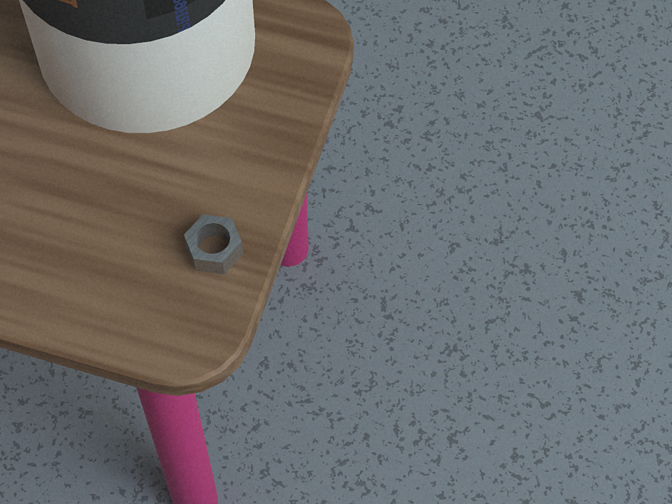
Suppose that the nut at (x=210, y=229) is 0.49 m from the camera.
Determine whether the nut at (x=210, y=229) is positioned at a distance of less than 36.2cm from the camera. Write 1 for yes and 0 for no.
0
